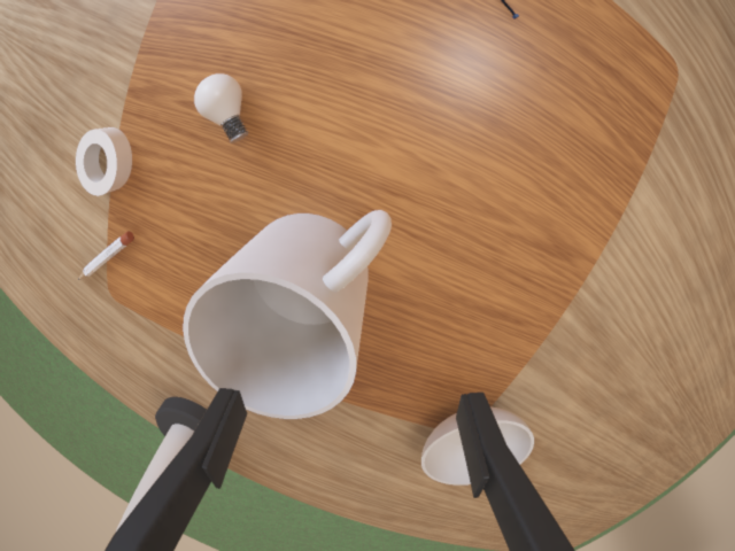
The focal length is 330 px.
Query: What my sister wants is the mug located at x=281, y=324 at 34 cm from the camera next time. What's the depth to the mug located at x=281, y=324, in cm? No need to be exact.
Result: approx. 25 cm
